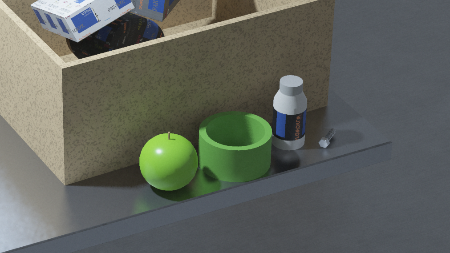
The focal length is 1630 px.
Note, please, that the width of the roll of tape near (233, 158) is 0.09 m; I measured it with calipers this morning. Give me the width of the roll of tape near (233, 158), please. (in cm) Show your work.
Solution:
Actual span = 9.0 cm, as given
There's nothing to calculate: the width is 9.0 cm.
